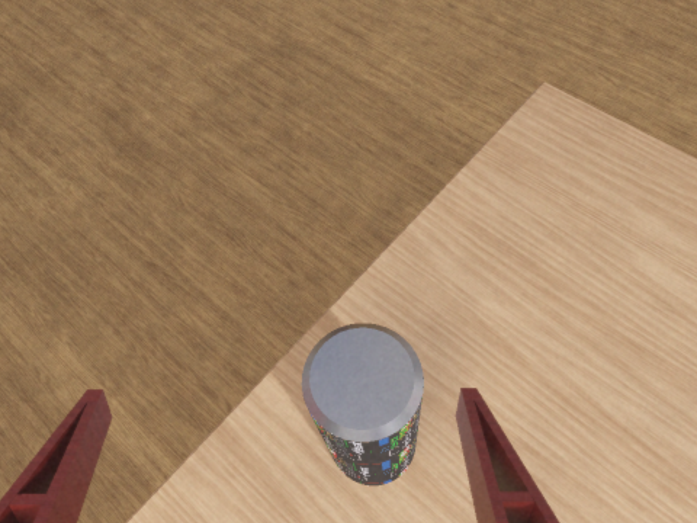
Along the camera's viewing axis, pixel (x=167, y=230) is 1556 millimeters out.
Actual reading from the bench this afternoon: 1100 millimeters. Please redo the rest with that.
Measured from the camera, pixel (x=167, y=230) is 1100 millimeters away.
